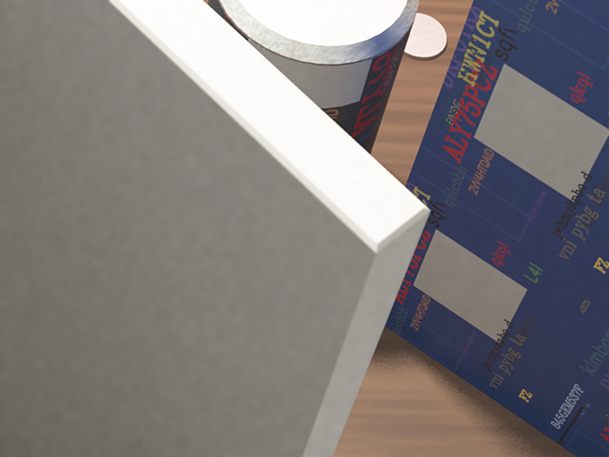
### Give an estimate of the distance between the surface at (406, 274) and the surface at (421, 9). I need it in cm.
Around 16 cm

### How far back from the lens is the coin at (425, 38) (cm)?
Around 68 cm

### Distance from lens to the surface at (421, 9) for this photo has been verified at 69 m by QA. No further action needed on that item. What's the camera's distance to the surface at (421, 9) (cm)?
69 m can't be right. It looks like about 69 cm.

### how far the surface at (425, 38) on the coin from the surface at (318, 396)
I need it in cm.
Around 36 cm

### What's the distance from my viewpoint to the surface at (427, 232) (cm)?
Around 55 cm

